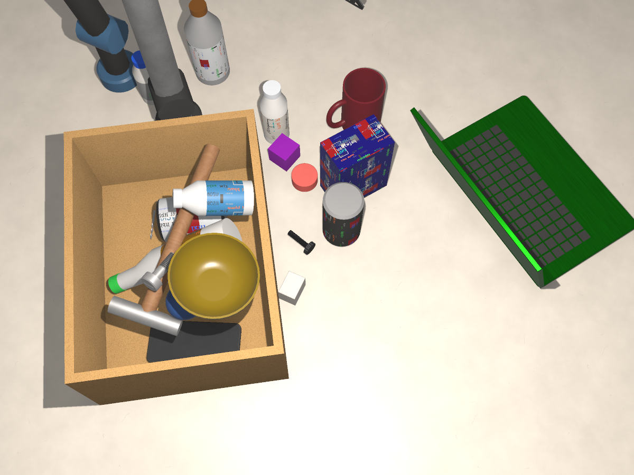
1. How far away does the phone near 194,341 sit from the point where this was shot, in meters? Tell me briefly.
That's 1.15 meters.
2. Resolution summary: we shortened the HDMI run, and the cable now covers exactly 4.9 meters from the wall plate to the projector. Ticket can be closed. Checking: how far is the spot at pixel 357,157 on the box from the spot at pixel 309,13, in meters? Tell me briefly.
0.45 meters
